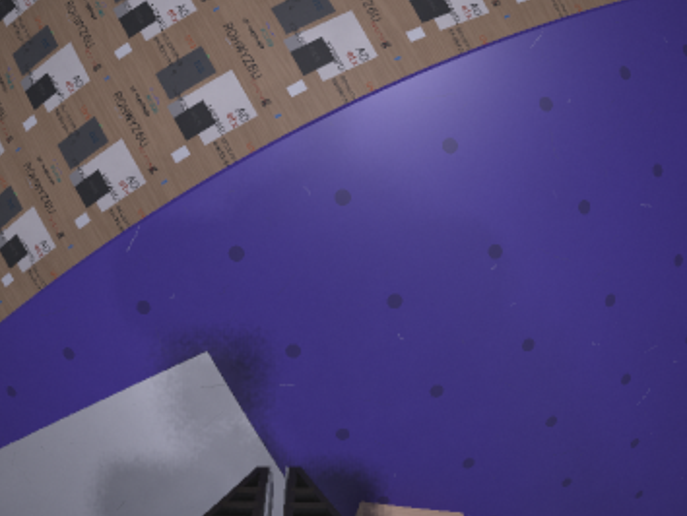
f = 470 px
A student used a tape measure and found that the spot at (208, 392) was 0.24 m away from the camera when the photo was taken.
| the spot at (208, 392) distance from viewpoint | 0.24 m. |
